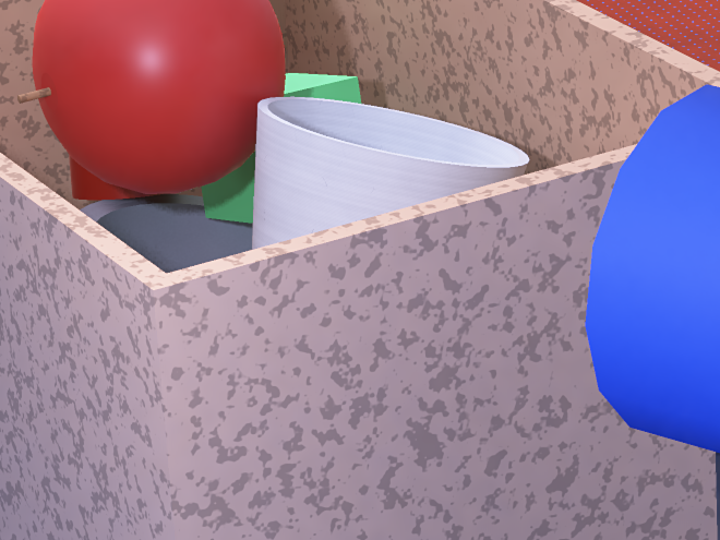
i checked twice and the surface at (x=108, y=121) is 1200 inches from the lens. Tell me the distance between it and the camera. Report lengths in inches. About 44 inches, going by the photo. Is 1200 inches a typo?
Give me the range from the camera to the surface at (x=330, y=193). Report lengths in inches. 42.7 inches
